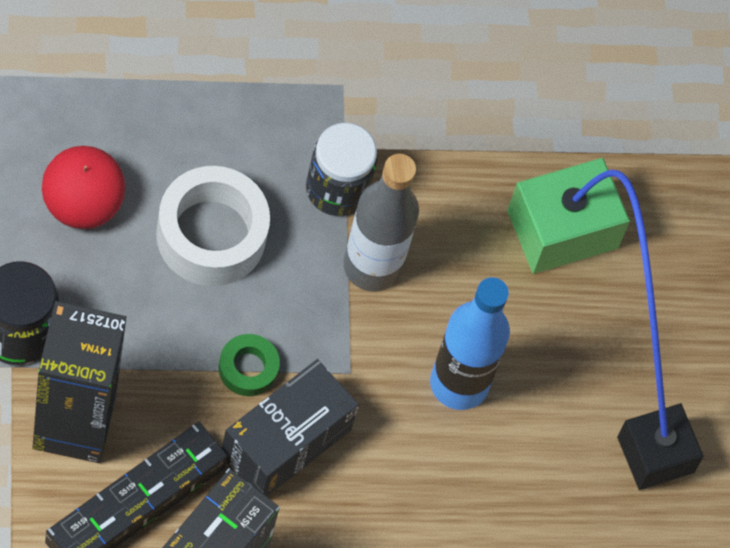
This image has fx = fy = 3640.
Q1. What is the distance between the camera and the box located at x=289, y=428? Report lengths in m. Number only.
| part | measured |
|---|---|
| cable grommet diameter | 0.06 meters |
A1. 3.52

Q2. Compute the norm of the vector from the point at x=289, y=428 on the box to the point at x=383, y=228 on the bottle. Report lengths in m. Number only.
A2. 0.21

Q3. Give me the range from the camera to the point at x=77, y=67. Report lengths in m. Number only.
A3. 4.64

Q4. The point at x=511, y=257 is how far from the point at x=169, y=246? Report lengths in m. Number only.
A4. 0.35

